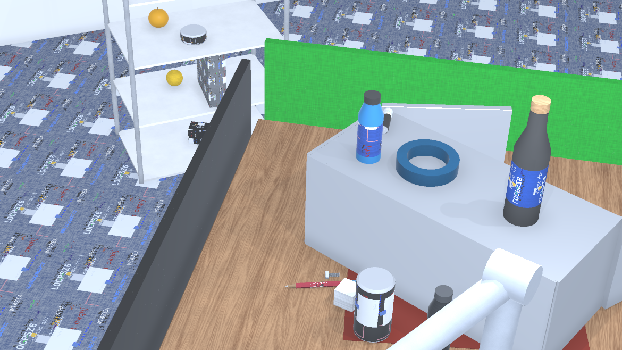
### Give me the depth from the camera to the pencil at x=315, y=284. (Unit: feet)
About 6.3 ft

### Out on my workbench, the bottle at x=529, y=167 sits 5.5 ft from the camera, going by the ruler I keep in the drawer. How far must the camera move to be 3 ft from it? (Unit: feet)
2.5 ft

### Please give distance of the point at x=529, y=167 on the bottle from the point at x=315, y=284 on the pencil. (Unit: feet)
About 1.5 ft

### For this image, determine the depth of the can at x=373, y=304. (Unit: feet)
About 5.8 ft

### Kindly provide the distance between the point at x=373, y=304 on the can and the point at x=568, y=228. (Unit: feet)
About 1.1 ft

